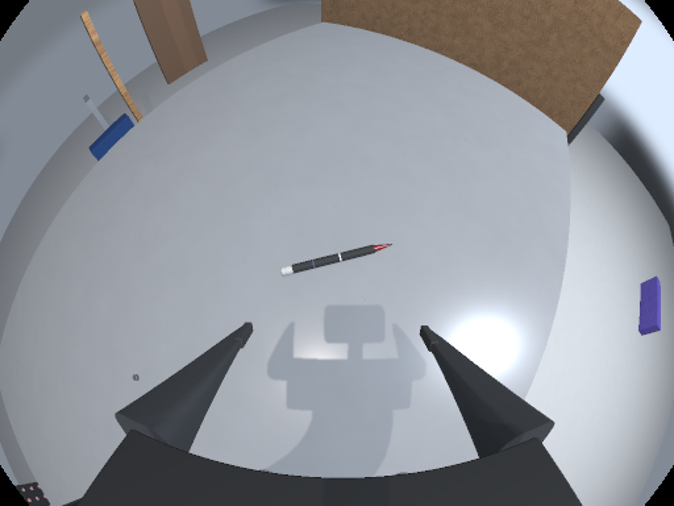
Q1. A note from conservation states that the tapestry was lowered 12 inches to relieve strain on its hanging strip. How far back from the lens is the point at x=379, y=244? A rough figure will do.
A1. 13 inches

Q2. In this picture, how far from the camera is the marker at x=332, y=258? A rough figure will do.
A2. 12 inches

